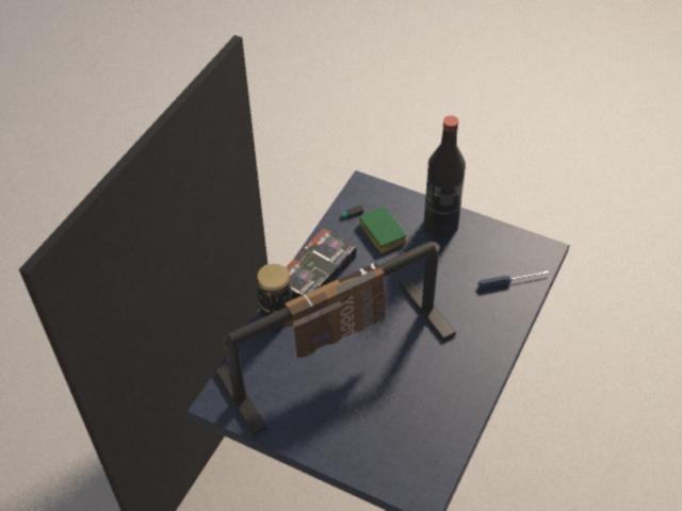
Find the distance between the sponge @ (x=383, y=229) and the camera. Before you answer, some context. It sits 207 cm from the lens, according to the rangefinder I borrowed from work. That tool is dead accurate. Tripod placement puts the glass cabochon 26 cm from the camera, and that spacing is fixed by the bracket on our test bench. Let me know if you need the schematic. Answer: 207 cm
